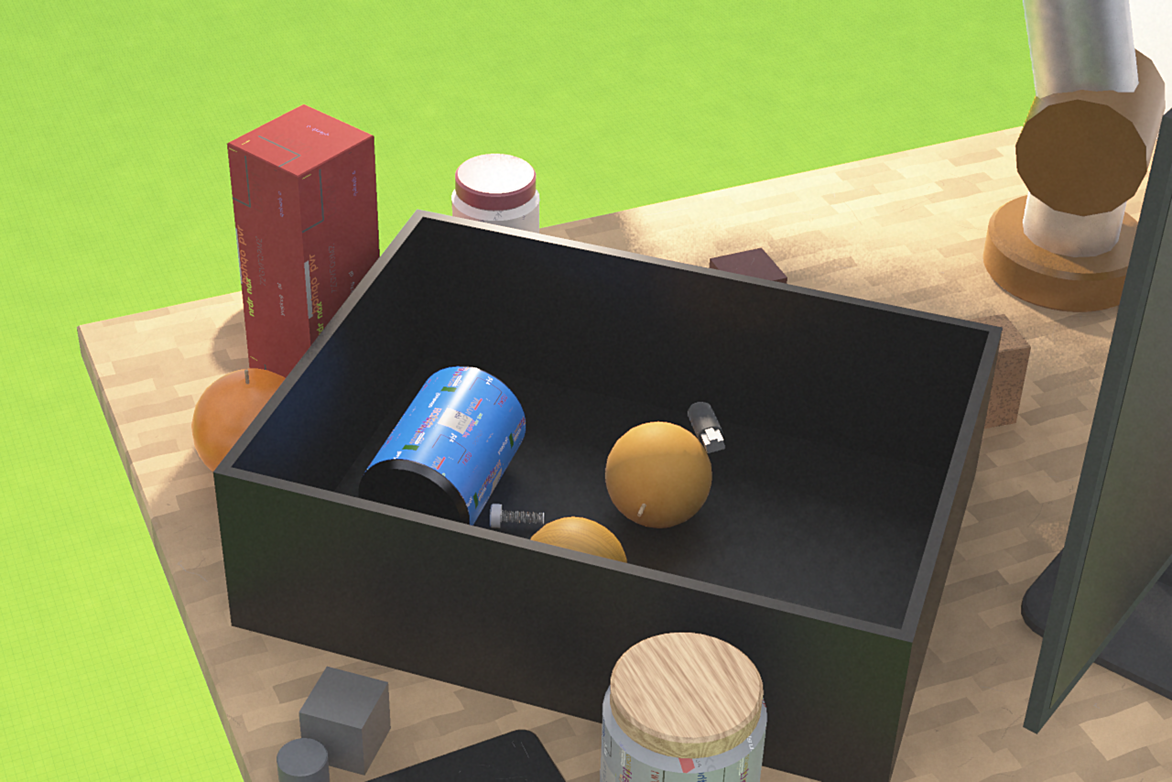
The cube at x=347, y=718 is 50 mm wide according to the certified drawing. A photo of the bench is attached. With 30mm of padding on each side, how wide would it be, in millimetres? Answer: 110mm
